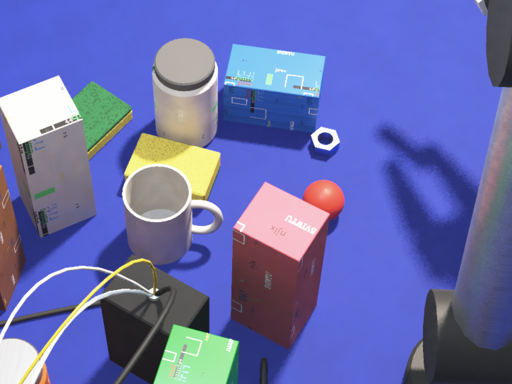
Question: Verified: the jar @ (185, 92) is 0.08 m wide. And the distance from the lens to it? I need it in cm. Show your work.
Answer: Actual span = 8.0 cm, as given
Opposite edges: (154, 93), (217, 93)
Span in the image = 217 - 154 = 63 px
Focal length: about 1210 px
Depth = focal length * actual span / span in the image = 1210 * 8.0 / 63 = 153.7 cm
